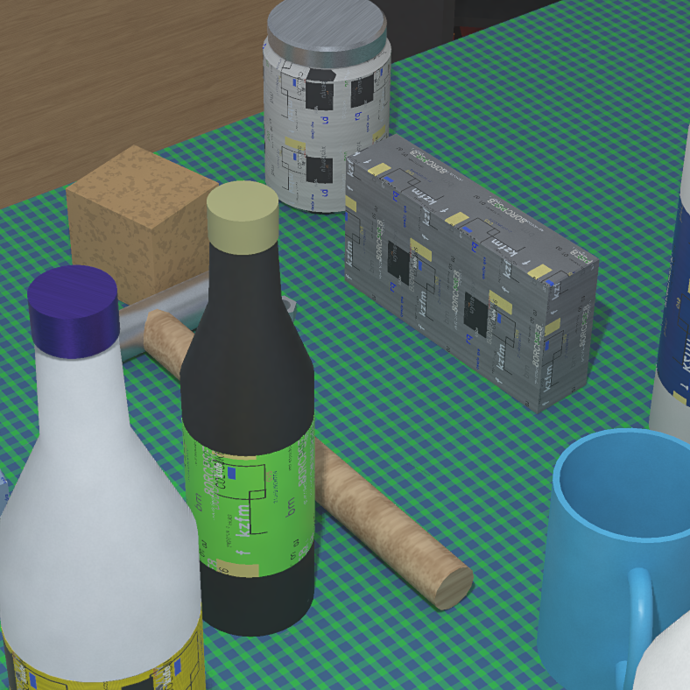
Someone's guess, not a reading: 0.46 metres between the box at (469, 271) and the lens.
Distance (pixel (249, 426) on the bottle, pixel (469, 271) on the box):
0.244 metres.
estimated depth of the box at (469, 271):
1.095 metres.
